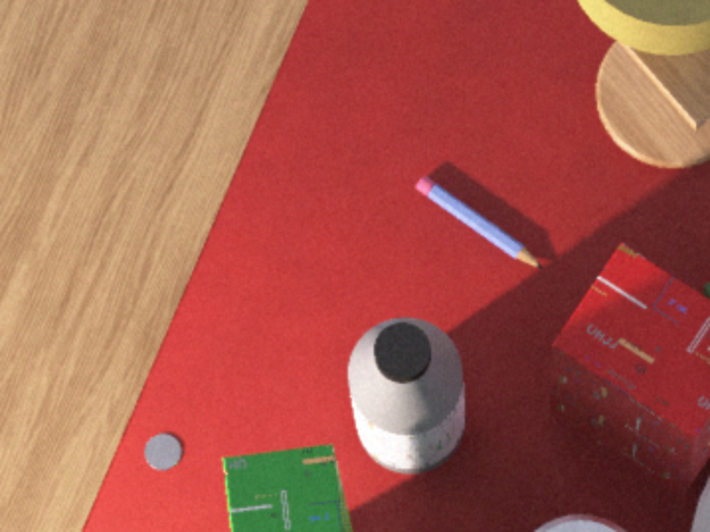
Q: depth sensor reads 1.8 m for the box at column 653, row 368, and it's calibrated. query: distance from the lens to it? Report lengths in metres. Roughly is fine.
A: 1.8
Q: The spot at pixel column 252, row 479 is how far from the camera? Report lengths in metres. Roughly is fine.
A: 1.7
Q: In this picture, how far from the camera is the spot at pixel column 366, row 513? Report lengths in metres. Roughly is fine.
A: 1.9
